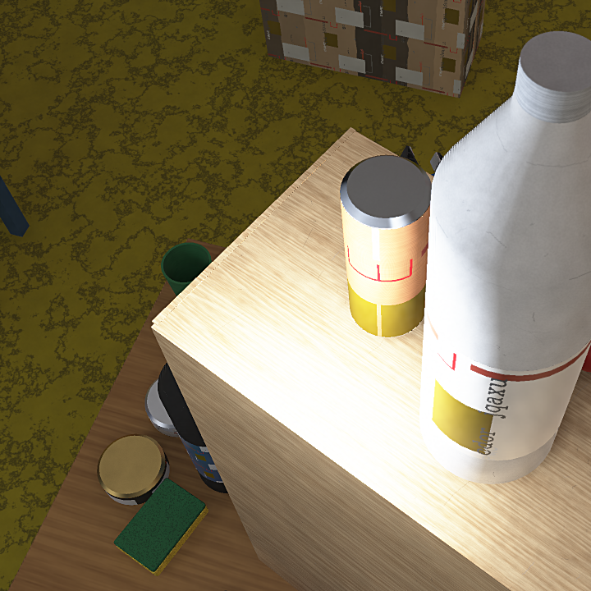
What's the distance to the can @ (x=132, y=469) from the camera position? approximately 114 cm
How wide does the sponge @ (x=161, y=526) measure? approximately 6.8 cm
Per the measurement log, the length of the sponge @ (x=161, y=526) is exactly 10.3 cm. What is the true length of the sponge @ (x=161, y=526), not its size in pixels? 10.3 cm
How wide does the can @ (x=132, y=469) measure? approximately 8.8 cm
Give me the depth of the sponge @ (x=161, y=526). approximately 115.6 cm
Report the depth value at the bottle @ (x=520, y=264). approximately 37.9 cm
